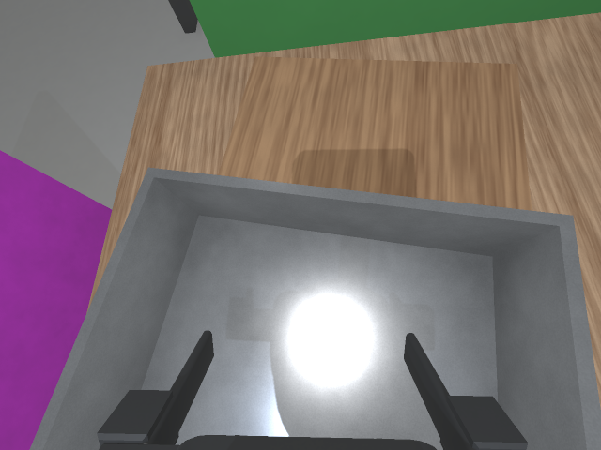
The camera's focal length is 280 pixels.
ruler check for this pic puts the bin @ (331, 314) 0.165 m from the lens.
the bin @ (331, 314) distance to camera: 0.165 m.
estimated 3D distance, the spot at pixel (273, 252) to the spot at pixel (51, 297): 0.499 m.
